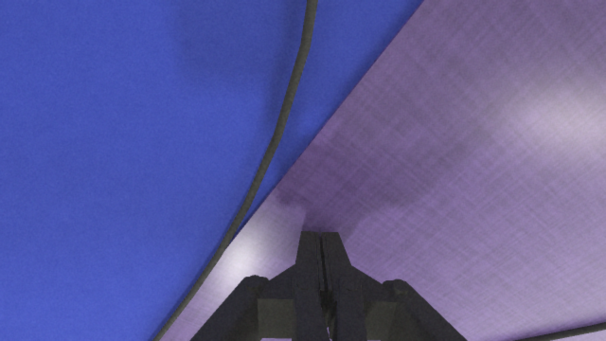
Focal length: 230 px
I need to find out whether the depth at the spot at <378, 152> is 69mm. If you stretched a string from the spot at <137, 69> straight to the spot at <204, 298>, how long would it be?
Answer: 104mm
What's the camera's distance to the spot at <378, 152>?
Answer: 84mm
